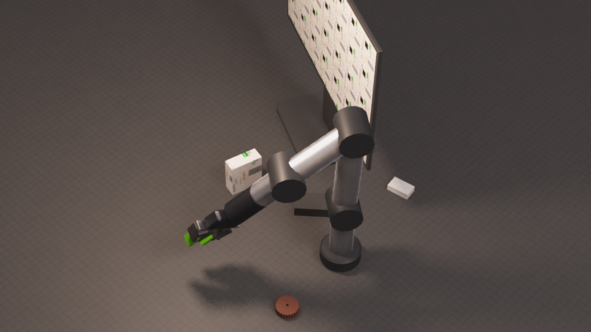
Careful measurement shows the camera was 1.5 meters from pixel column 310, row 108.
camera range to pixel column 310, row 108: 1.5 meters.
